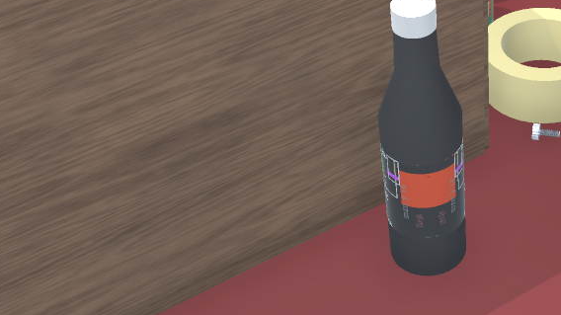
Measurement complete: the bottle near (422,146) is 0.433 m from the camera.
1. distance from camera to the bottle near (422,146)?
That's 0.433 m.
